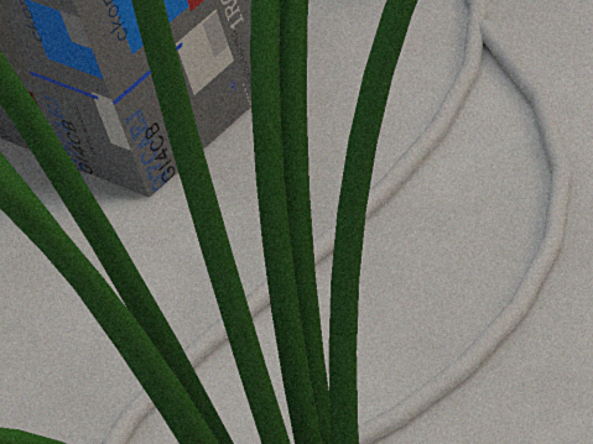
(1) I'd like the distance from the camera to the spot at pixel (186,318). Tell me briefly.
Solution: 0.801 meters from the camera.
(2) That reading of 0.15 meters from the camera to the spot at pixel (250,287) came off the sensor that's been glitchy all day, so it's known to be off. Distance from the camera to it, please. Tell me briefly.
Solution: Close to 0.803 meters.
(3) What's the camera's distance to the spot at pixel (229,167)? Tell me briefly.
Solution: It's about 0.845 meters away.
